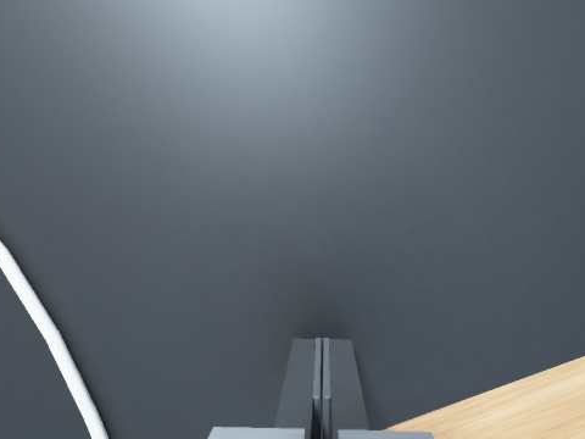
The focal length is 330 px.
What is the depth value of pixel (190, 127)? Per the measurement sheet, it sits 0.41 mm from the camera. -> About 106 mm, going by the photo. Is 0.41 mm a typo?
